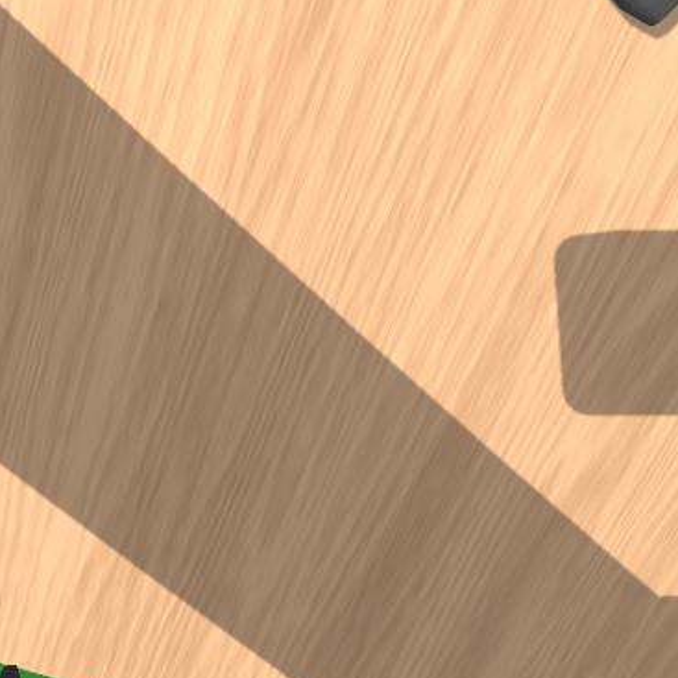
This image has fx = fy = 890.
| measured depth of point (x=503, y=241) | 202 mm. |
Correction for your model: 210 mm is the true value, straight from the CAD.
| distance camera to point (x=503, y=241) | 210 mm. |
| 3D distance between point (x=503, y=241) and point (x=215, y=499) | 104 mm. |
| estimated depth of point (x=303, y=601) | 256 mm. |
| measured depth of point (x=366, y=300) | 218 mm. |
